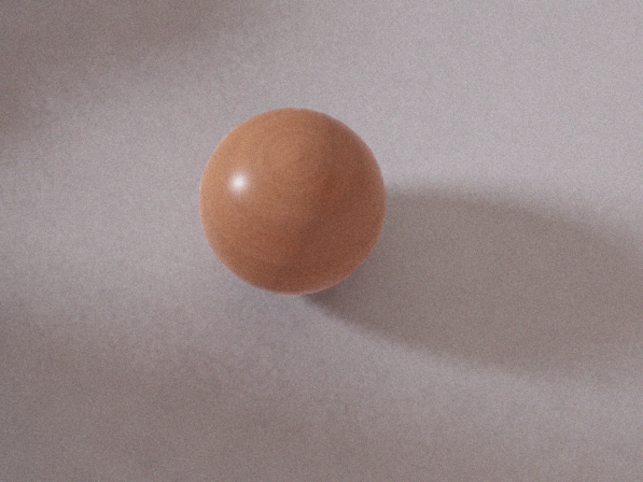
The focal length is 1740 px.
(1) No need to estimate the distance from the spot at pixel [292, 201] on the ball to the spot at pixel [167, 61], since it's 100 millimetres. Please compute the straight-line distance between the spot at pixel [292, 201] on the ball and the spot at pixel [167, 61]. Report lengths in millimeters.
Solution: 100 millimetres
